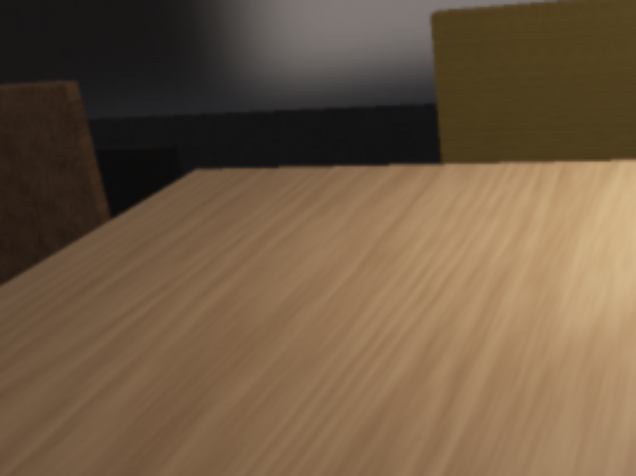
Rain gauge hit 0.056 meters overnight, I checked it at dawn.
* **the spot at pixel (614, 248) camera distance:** 0.521 meters
